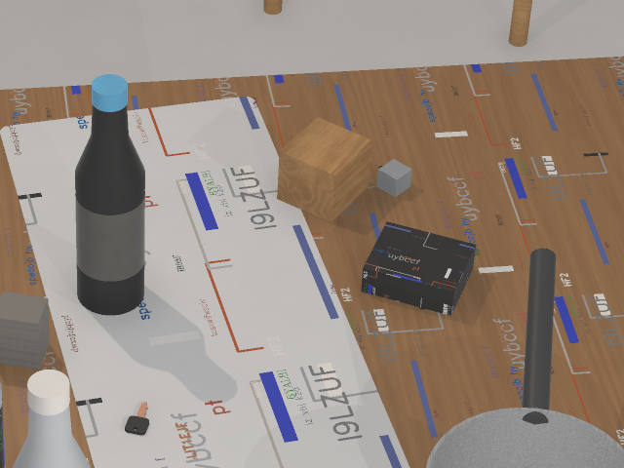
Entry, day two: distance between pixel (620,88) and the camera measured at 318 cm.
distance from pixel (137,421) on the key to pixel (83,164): 30 cm
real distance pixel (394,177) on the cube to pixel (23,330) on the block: 55 cm
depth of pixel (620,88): 318 cm
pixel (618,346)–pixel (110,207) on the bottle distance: 62 cm
